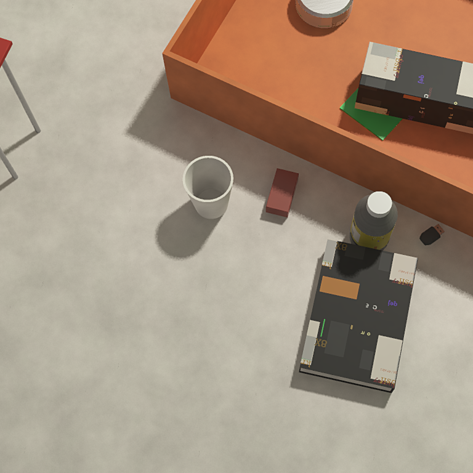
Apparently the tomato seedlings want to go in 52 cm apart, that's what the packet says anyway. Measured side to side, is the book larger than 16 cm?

no

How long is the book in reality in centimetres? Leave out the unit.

17.9

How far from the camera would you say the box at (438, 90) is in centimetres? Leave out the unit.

122.8

